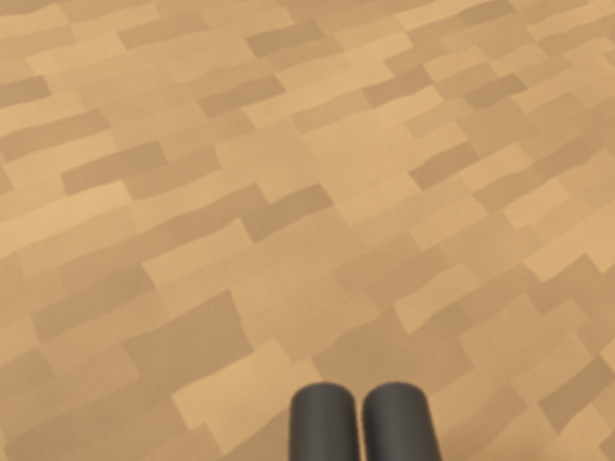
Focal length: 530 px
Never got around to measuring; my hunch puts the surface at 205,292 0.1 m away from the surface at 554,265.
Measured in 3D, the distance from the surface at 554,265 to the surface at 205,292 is 0.108 m.
